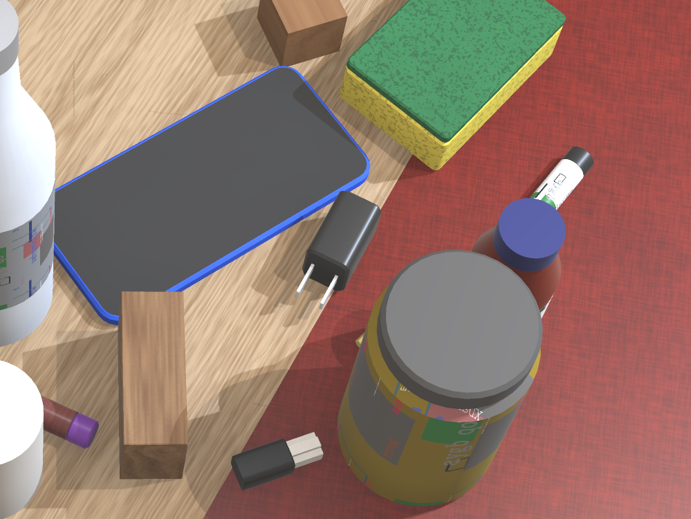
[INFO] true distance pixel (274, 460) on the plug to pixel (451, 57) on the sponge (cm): 22.9
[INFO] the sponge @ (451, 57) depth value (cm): 106.9
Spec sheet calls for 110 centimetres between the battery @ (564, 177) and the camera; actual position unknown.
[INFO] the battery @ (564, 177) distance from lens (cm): 107.1
